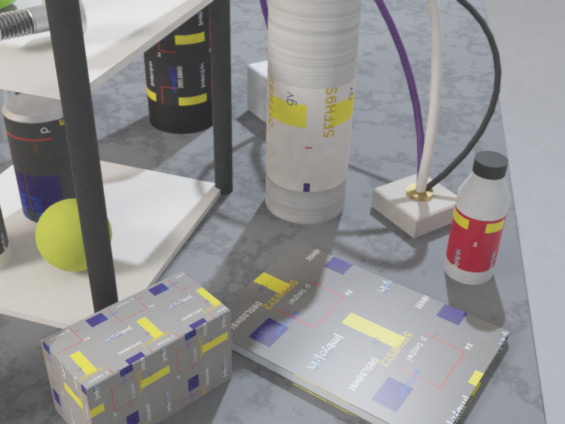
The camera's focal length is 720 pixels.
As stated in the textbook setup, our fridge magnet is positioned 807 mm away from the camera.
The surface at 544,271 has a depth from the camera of 2186 mm.
